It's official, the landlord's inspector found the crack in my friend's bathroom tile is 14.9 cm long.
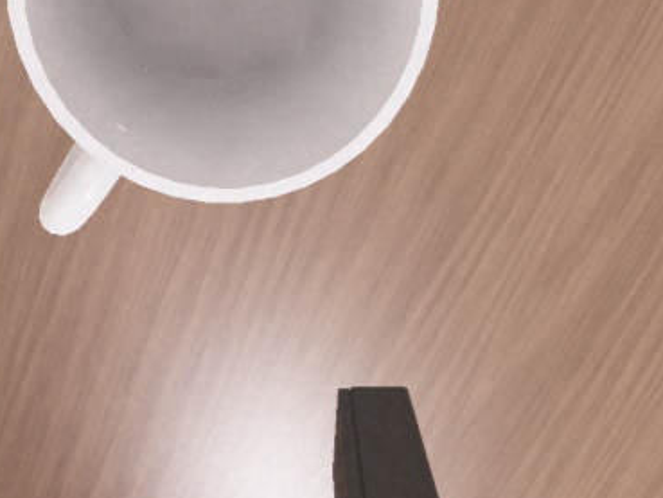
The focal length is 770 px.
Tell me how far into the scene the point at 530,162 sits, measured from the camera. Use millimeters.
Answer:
286 mm
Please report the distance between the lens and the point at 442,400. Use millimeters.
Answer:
324 mm
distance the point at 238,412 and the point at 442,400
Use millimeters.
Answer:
84 mm
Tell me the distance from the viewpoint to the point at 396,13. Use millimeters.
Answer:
166 mm
